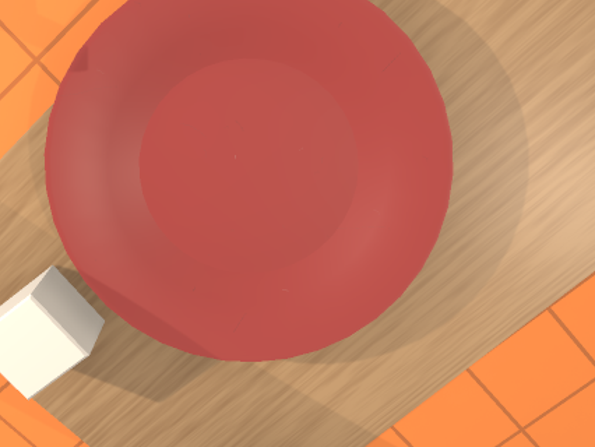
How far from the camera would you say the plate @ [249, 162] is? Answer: Approx. 34.7 cm
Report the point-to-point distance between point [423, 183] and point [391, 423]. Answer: Approx. 14.8 cm
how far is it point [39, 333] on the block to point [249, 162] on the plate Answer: Approx. 13.2 cm
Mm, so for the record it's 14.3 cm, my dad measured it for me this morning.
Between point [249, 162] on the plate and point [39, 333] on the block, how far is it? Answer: 14.3 cm
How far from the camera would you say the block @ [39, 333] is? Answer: Approx. 35.5 cm
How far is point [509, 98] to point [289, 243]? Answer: Approx. 14 cm
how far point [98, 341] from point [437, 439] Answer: Approx. 22 cm
